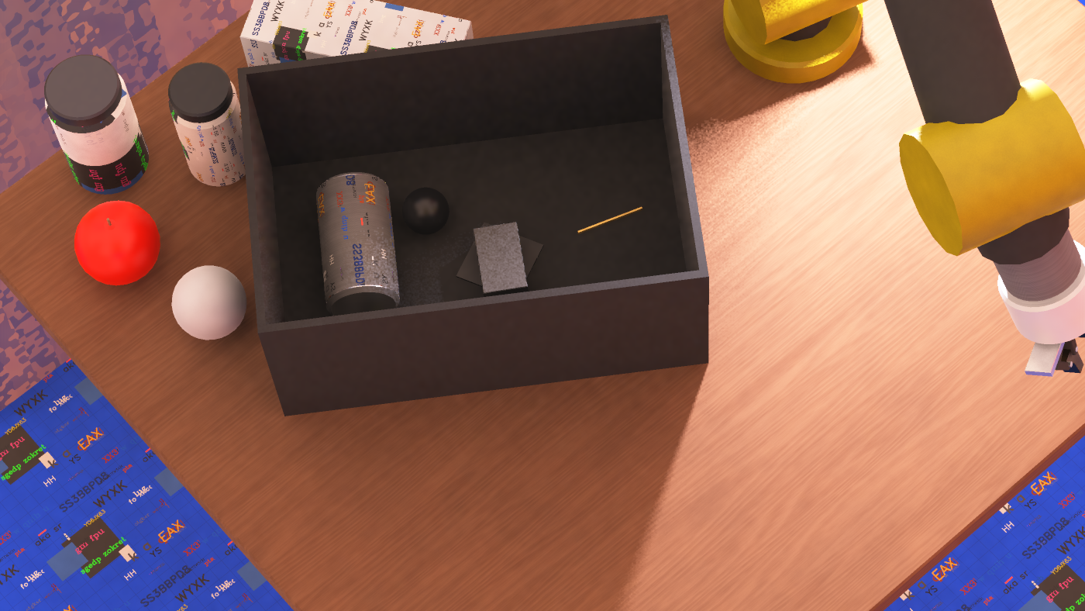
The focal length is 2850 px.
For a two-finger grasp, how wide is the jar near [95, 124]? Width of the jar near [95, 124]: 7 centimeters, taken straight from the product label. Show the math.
Actual size ≈ 7.0 cm (your figure)
So the width is 7.0 cm.
